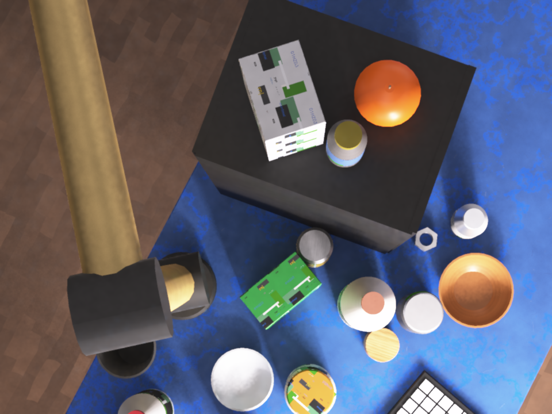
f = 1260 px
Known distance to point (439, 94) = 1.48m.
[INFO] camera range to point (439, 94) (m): 1.48
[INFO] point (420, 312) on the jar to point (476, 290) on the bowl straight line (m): 0.16
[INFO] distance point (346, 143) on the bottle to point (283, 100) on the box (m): 0.09
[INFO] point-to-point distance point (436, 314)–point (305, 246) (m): 0.21
